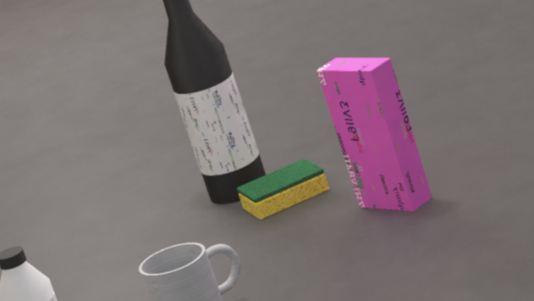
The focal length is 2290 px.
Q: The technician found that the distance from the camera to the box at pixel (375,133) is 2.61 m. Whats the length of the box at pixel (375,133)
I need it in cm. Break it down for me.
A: Depth = 261.0 cm (from the question)
Endpoints: (351, 57), (398, 210)
Size in the image = sqrt((398 - 351)^2 + (210 - 57)^2) = 160 px
Physical size = depth * size in the image / focal length = 261.0 * 160 / 2290 = 18.2 cm
